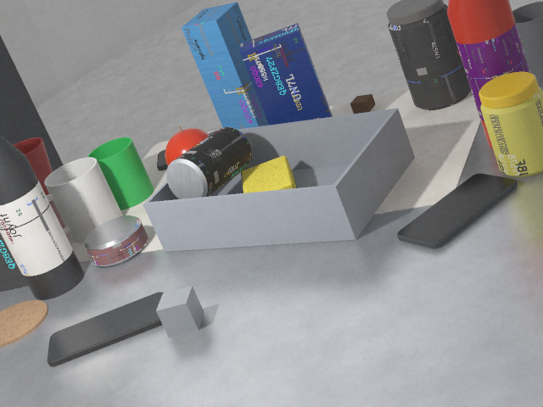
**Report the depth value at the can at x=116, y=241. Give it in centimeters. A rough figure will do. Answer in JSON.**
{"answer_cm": 160}

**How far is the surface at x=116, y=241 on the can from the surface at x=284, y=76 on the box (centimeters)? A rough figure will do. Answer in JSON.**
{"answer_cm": 33}

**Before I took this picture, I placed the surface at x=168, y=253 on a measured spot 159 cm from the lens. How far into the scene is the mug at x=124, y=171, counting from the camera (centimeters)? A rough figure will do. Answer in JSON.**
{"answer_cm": 176}

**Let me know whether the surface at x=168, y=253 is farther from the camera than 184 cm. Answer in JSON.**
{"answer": false}

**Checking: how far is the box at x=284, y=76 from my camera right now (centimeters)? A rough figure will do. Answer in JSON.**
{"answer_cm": 166}

